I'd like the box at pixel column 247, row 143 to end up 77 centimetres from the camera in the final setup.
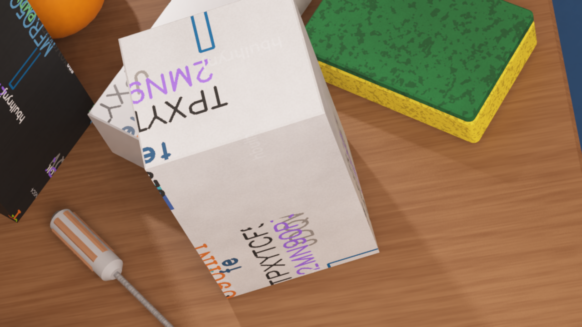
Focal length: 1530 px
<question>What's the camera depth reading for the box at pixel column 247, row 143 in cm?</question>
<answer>59.6</answer>
